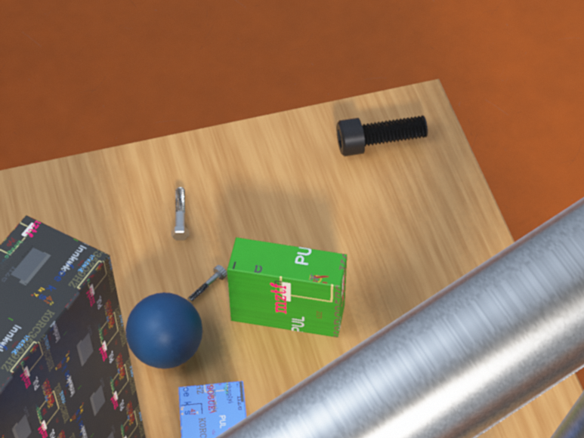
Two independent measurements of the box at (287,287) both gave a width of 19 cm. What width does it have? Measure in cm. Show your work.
Actual size: about 19.0 cm, as given
So the width is 19.0 cm.
